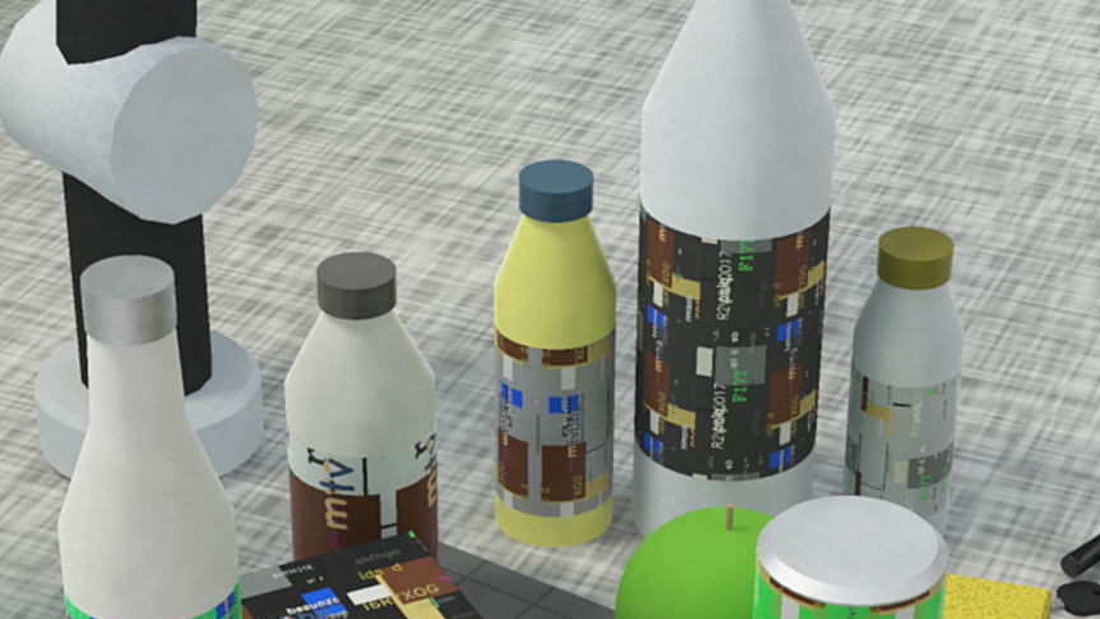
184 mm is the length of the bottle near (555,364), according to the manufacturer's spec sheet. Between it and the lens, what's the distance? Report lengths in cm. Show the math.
True size ~ 18.4 cm (as stated)
Edges: (555, 160), (555, 546)
Size in pixels = 546 - 160 = 386 px
Focal length ~ 2980 px
Distance from the camera = focal length * true size / size in pixels = 2980 * 18.4 / 386 = 142.1 cm
